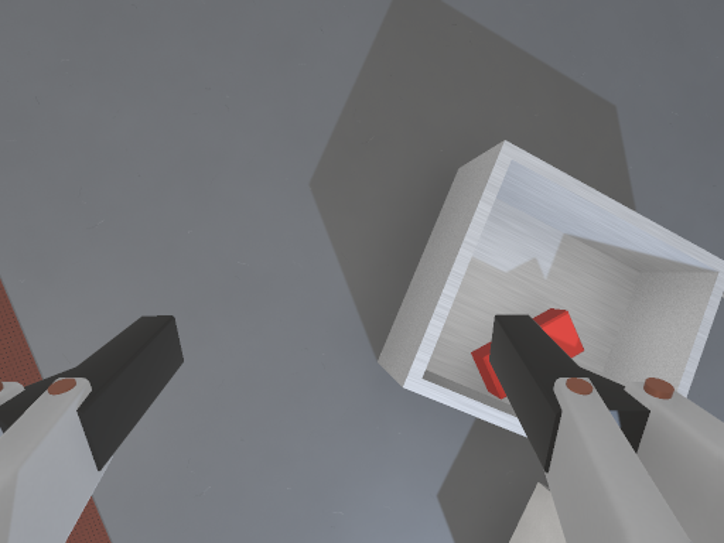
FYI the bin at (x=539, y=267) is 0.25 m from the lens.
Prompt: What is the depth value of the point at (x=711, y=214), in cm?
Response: 28 centimeters

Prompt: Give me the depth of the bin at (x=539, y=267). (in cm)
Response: 25 centimeters

